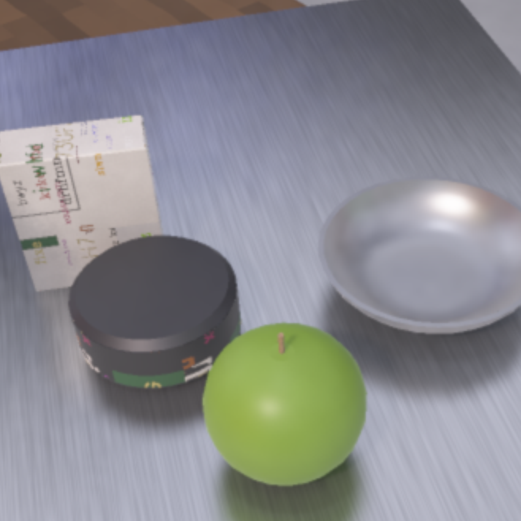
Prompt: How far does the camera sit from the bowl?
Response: 53.1 cm

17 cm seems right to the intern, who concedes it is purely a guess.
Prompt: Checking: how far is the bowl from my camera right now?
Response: 53.1 cm

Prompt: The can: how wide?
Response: 8.3 cm

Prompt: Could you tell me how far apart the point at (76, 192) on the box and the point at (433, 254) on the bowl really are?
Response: 19.8 cm

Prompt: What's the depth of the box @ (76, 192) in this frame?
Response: 47.7 cm

